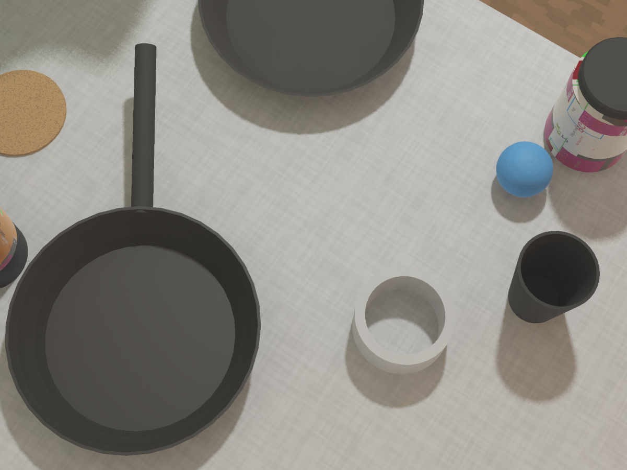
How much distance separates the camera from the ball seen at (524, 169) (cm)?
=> 96.1 centimeters
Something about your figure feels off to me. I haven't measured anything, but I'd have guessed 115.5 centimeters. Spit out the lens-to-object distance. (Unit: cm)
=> 96.1 centimeters
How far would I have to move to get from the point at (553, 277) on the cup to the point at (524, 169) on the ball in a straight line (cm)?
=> 11.1 centimeters
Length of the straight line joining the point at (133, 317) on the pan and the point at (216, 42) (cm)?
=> 29.9 centimeters
